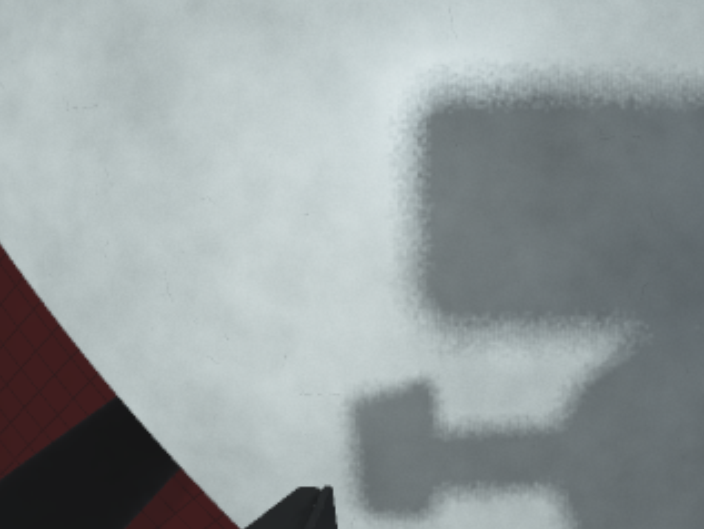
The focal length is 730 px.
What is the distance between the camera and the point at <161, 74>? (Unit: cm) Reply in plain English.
Estimated at 27.7 cm.
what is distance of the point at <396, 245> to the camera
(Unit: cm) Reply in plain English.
Depth: 27.2 cm.
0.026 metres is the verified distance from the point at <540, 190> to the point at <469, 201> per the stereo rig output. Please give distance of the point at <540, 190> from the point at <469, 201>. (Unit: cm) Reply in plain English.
The answer is 2.6 cm.
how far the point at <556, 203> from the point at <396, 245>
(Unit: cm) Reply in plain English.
I get 6 cm.
